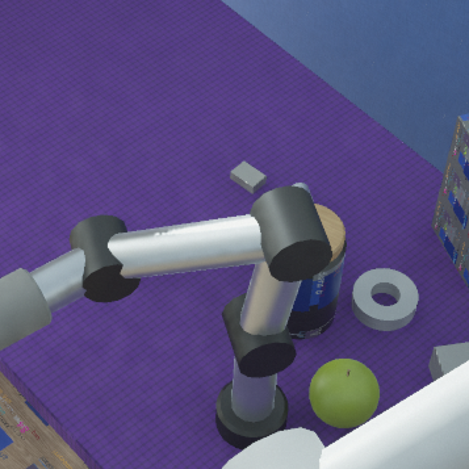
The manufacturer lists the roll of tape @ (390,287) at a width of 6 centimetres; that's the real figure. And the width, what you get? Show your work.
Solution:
Physical span ≈ 6.0 cm, as given
Answer: 6.0 cm
